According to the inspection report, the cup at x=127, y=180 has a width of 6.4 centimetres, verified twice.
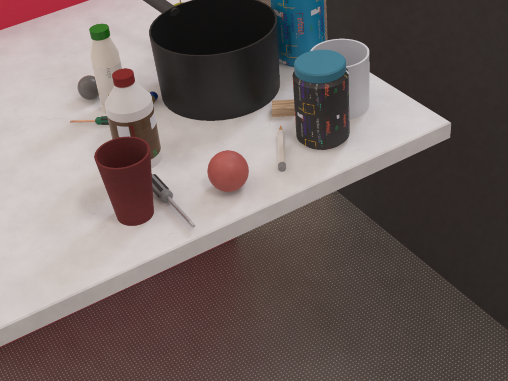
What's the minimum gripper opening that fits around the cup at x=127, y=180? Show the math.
Physical size = 6.4 cm (given)
Answer: 6.4 cm
